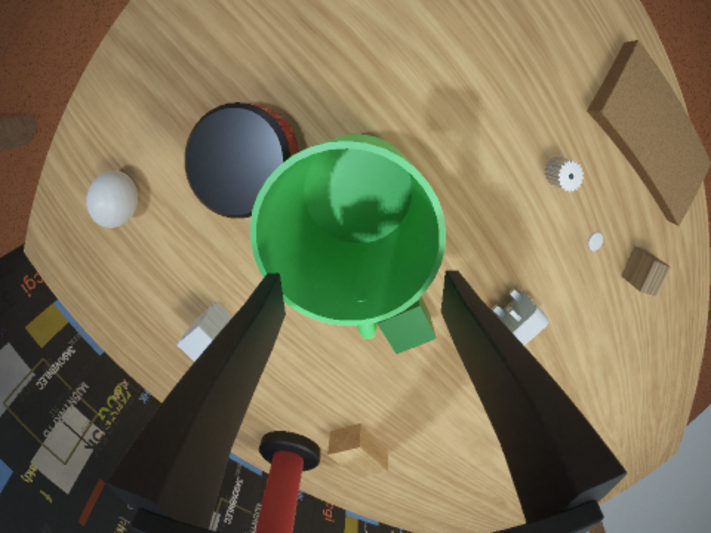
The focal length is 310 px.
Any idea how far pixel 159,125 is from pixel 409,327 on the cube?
Approx. 278 mm

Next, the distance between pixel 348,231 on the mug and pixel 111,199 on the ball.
Approx. 207 mm

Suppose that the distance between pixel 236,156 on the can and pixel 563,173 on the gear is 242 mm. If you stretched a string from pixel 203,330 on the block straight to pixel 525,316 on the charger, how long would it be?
Approx. 287 mm

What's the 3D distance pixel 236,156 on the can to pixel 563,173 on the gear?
242 mm

